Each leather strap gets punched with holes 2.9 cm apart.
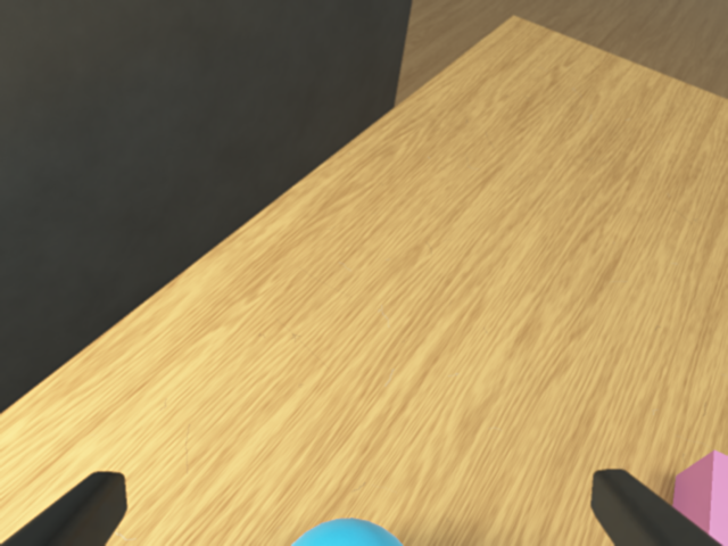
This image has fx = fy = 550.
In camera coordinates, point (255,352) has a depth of 35.2 cm.
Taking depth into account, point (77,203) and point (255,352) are 24.1 cm apart.
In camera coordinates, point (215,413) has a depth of 32.2 cm.
